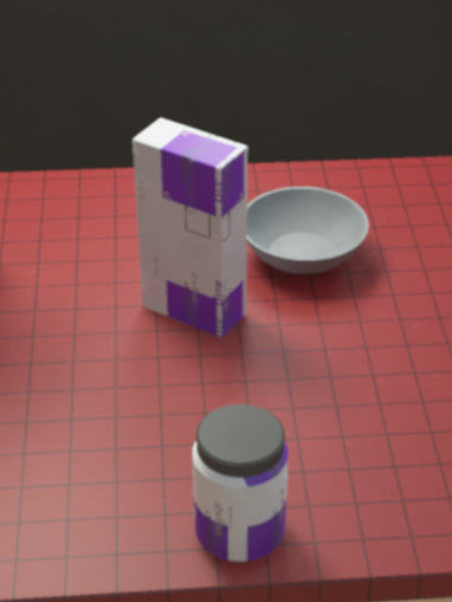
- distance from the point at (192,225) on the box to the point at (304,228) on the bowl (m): 0.21
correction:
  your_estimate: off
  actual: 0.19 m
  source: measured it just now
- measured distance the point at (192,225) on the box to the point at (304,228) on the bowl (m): 0.19
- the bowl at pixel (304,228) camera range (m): 1.14
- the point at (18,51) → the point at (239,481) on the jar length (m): 0.79
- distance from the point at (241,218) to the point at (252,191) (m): 0.22
